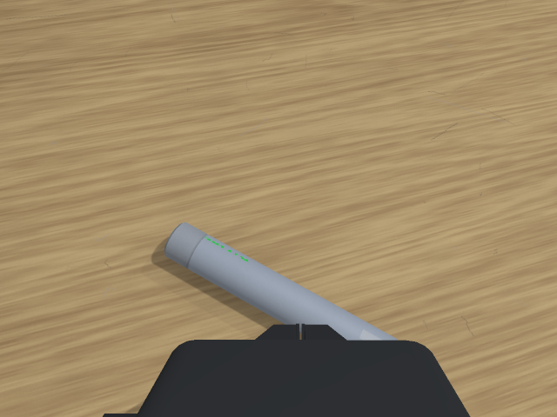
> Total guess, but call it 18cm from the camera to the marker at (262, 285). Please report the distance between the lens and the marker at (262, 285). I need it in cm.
19.6cm
